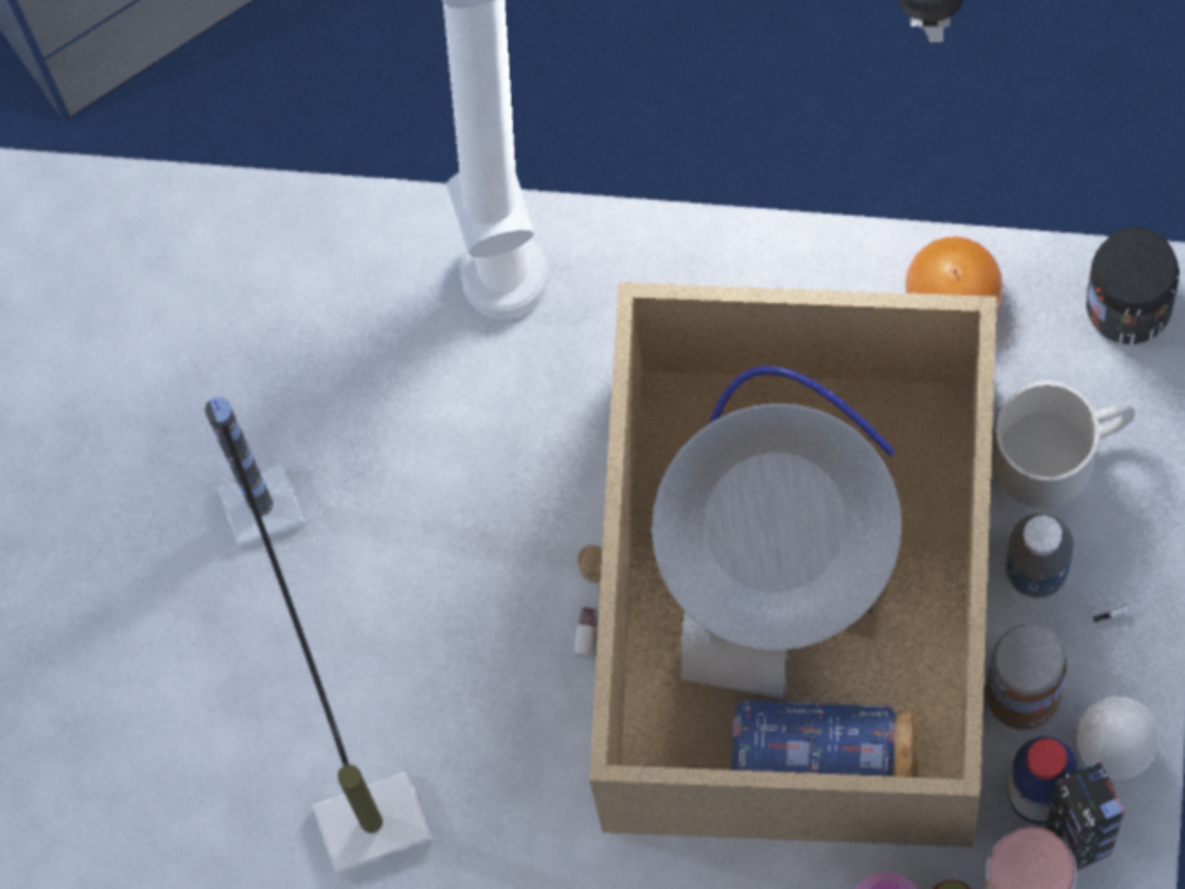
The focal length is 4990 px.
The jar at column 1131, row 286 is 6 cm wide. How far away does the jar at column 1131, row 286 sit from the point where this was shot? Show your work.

Physical size ≈ 6.0 cm (as stated)
Edges: (1090, 277), (1175, 294)
Apparent size = √((1175 − 1090)² + (294 − 277)²) = 87 px
Distance from the camera = focal length × physical size / apparent size = 4990 × 6.0 / 87 = 344.1 cm
